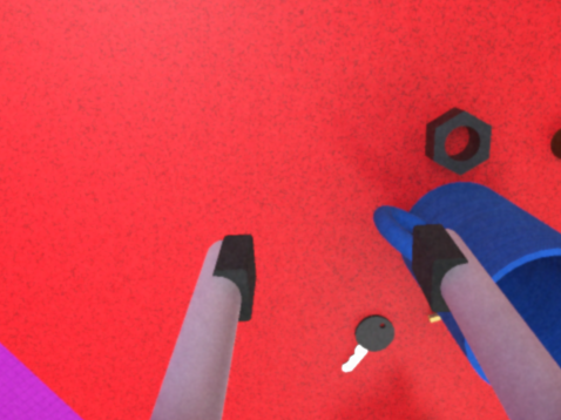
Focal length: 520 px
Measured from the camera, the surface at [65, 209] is 309 mm away.
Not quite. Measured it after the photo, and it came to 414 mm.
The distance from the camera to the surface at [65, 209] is 414 mm.
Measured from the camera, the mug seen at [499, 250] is 300 mm away.
